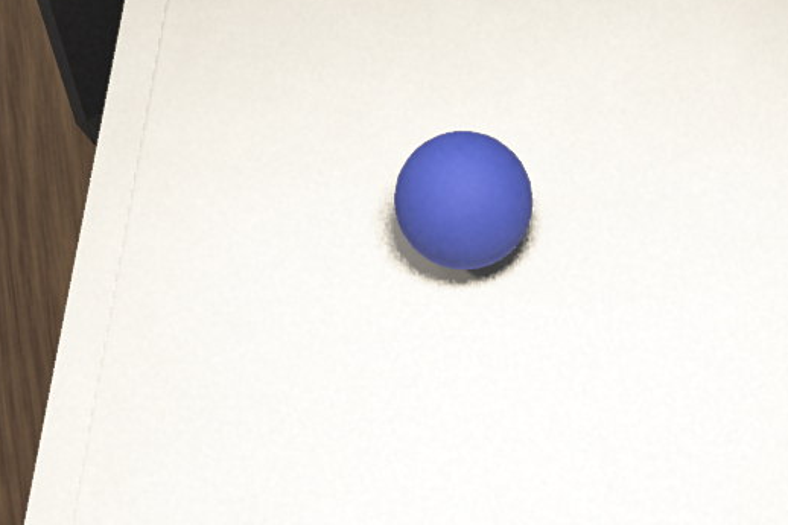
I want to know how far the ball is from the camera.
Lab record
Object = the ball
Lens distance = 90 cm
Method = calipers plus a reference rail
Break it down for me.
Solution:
Distance from the camera = 90.0 cm (from the question)
No estimate is needed, so the answer is 90.0 cm.
